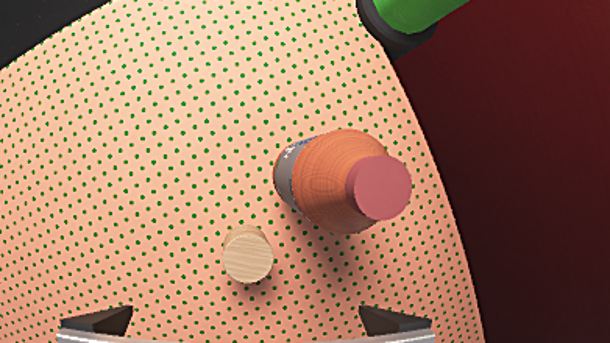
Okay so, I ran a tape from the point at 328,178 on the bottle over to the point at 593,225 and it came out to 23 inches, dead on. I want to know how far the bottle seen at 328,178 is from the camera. 7 inches
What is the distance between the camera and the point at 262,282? 13 inches
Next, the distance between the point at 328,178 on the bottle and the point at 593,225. 23 inches
